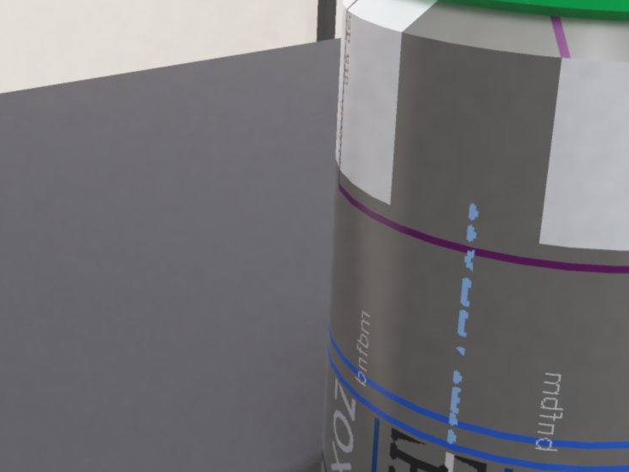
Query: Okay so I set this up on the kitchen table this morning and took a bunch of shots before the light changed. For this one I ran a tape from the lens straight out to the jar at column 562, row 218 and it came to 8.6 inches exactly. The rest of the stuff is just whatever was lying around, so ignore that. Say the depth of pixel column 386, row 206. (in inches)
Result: 9.5 inches
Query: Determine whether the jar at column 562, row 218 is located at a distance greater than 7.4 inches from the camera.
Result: yes
